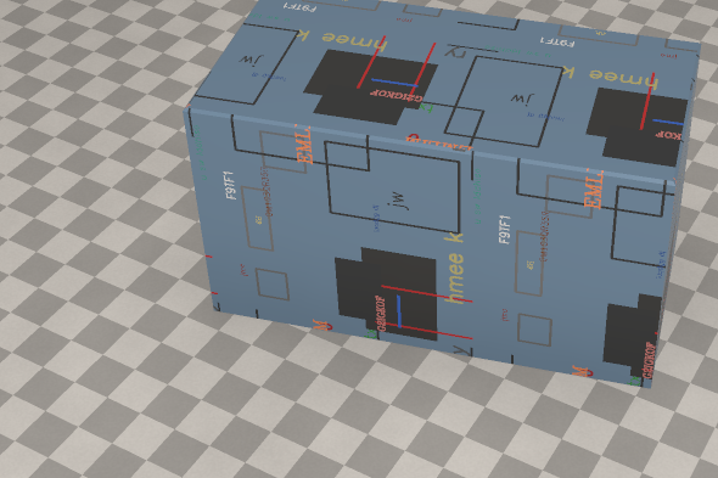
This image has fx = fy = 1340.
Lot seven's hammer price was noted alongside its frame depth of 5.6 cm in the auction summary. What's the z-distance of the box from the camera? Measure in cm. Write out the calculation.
Actual span ≈ 13.2 cm
Edge pixels: (188, 151), (678, 216)
Span in pixels = √((678 - 188)² + (216 - 151)²) = 494 px
Depth = focal length × actual span / span in pixels = 1340 × 13.2 / 494 = 35.8 cm
